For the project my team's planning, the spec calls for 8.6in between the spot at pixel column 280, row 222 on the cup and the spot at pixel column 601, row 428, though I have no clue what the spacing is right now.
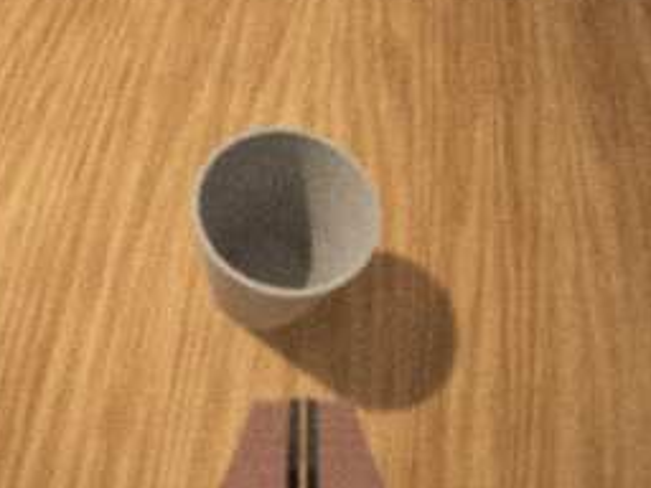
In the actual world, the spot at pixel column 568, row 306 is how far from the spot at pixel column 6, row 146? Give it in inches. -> Roughly 15.2in.
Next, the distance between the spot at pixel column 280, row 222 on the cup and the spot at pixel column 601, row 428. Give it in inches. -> The distance is about 9.7in.
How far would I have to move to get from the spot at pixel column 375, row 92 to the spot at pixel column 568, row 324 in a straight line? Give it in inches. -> About 8.3in apart.
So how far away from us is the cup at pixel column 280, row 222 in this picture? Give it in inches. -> Depth: 14in.
